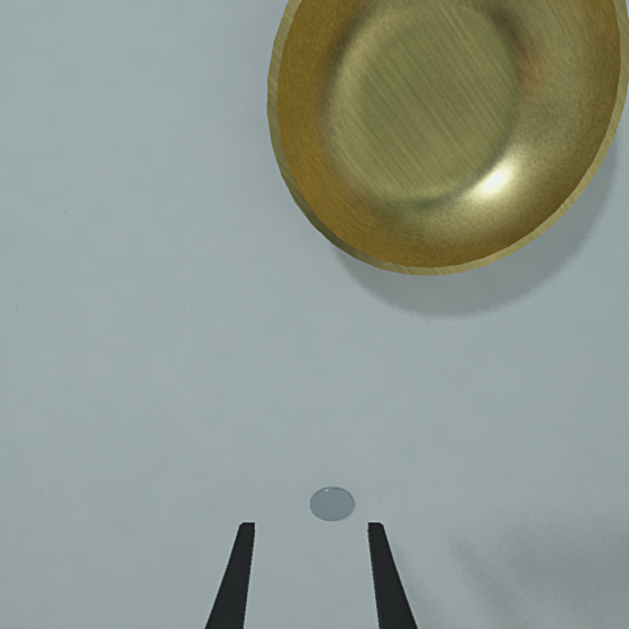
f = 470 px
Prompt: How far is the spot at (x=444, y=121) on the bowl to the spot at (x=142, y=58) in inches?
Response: 4.2 inches

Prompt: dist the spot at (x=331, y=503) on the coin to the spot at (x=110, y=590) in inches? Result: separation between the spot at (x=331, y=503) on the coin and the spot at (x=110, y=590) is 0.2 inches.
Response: 0.2 inches can't be right. It looks like about 5.7 inches.

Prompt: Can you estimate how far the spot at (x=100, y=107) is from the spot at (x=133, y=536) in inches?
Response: 8.4 inches

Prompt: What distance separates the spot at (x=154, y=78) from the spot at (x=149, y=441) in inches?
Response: 6.3 inches

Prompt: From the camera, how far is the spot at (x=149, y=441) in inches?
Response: 8.9 inches

